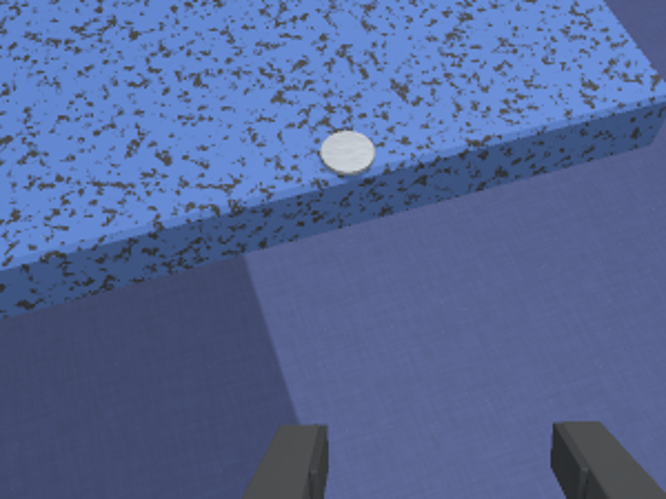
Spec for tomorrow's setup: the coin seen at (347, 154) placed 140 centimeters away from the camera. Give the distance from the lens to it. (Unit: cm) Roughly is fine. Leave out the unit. 25
